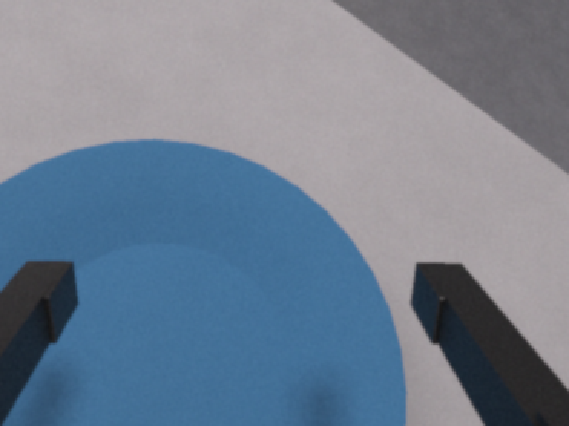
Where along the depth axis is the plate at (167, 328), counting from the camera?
I'd say 22.3 centimetres.
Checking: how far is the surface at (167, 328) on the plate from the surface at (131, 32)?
Around 16 centimetres.
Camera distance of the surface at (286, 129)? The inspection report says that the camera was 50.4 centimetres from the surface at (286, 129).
I'll go with the given 50.4 centimetres.
